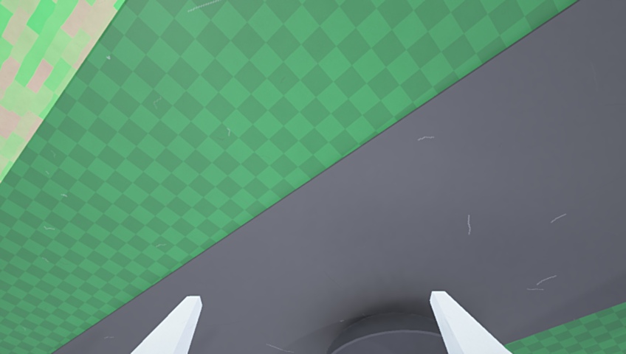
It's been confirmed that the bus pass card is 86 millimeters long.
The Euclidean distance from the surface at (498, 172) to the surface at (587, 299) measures 179 millimeters.
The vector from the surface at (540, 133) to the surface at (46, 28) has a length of 985 millimeters.
